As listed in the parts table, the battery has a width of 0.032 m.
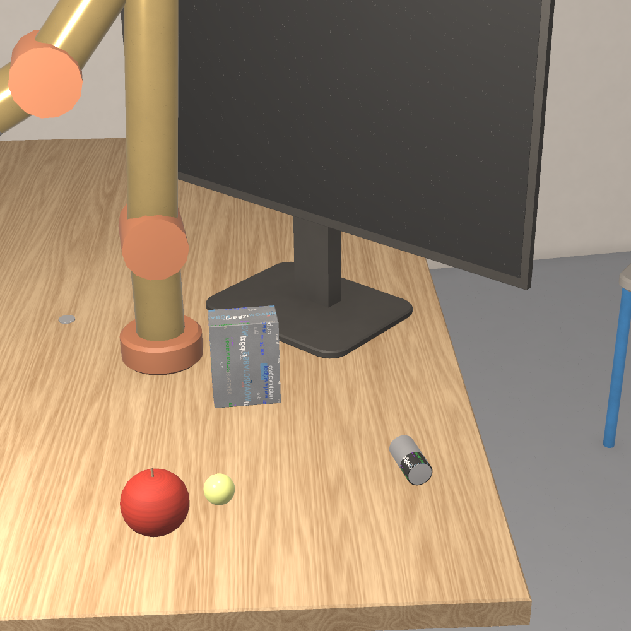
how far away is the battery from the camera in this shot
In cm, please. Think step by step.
True span ≈ 3.2 cm (your figure)
Endpoints: (399, 467), (422, 452)
Span in pixels = sqrt((422 - 399)^2 + (467 - 452)^2) = 27 px
Focal length ≈ 1150 px
Depth = focal length * true span / span in pixels = 1150 * 3.2 / 27 = 136.3 cm
